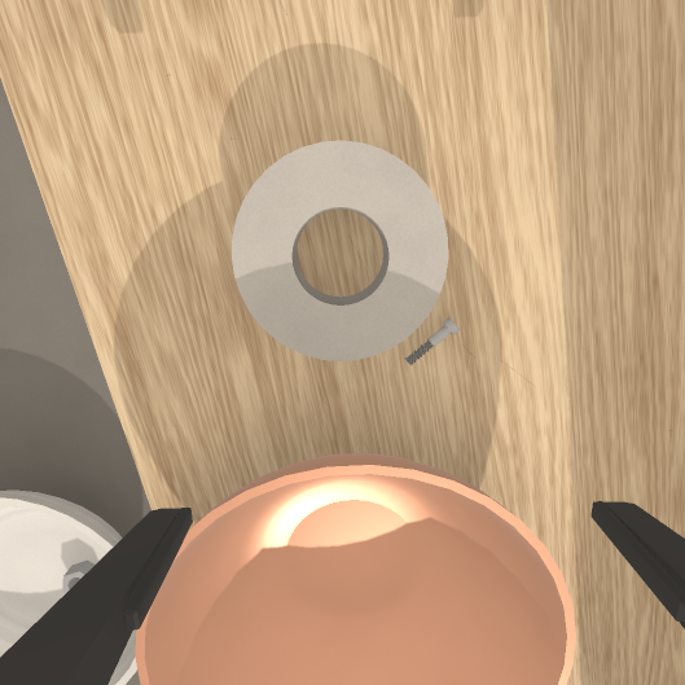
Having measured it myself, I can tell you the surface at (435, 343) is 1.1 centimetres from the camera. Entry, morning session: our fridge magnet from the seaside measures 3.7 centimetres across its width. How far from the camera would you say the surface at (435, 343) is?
I think there's been a mix-up: it looks like 17.3 centimetres, not 1.1 centimetres.
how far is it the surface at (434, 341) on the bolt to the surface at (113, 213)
approximately 12.6 centimetres
